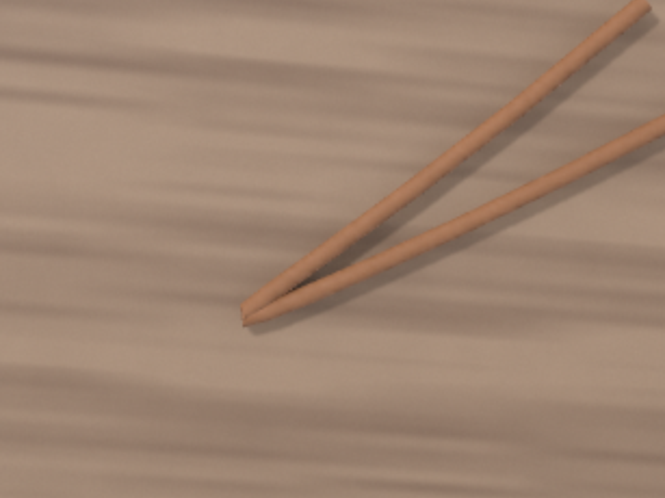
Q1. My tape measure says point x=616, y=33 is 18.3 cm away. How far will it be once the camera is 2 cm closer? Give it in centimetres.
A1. 16.3 cm

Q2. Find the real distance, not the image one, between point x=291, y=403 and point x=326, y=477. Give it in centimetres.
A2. Roughly 1.4 cm

